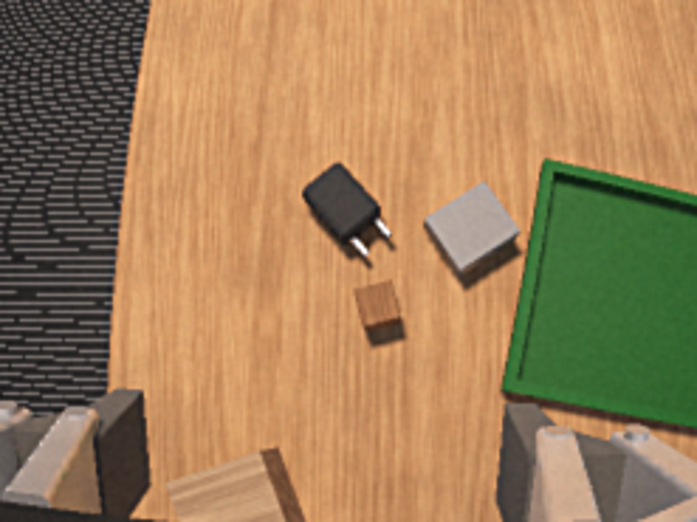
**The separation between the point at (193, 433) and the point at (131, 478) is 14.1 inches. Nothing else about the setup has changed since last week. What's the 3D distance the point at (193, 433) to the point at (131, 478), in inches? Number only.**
14.1

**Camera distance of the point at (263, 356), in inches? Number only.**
19.6

